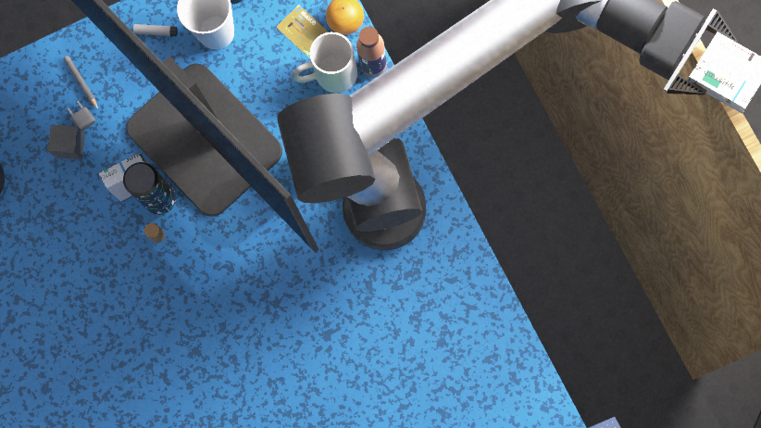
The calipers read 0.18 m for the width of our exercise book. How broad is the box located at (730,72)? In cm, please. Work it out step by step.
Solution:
Distance from the camera ≈ 167.9 cm
Edges: (702, 54), (757, 89)
Size in pixels = √((757 − 702)² + (89 − 54)²) = 65 px
Focal length ≈ 1220 px
Physical size = distance from the camera × size in pixels / focal length = 167.9 × 65 / 1220 = 8.9 cm
